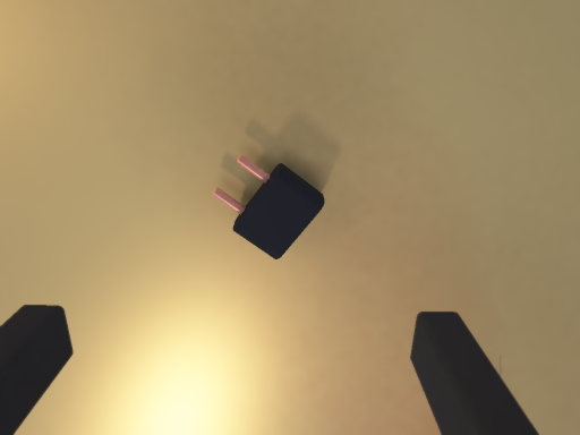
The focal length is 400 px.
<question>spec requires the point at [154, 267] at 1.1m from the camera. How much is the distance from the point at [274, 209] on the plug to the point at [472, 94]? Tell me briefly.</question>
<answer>0.102m</answer>
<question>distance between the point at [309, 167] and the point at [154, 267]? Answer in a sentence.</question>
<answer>It's about 0.095m.</answer>
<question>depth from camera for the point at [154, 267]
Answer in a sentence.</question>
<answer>That's 0.207m.</answer>
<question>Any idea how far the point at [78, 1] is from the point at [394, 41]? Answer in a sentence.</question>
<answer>My estimate is 0.131m.</answer>
